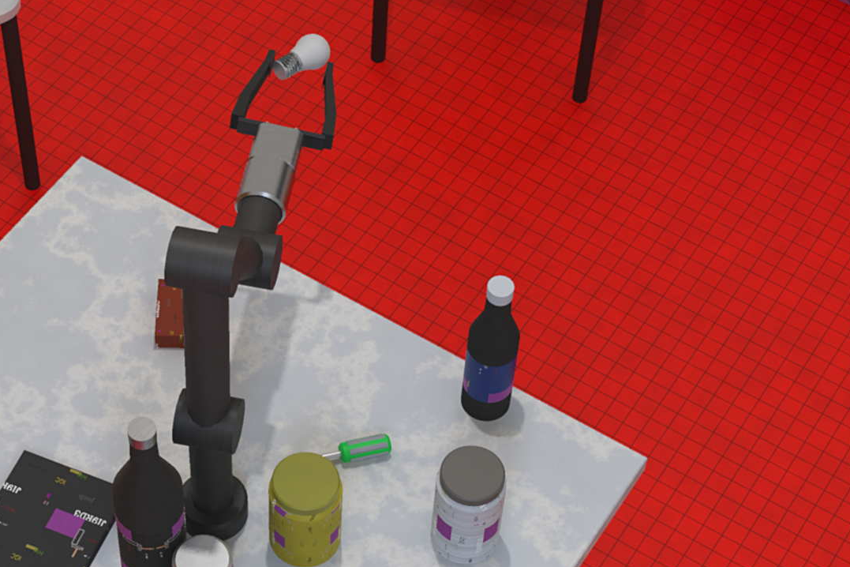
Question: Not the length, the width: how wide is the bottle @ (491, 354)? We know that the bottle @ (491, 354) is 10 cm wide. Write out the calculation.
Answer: True size ≈ 10.0 cm (from the question)
So the width is 10.0 cm.
